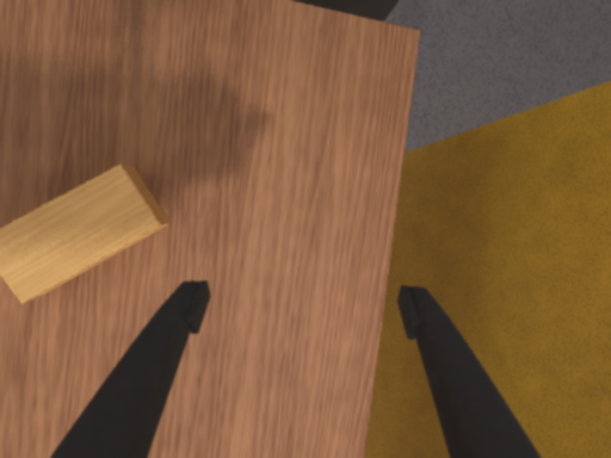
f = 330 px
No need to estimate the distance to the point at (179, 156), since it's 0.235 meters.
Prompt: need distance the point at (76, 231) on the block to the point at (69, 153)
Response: 0.06 meters

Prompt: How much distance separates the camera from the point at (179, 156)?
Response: 0.235 meters

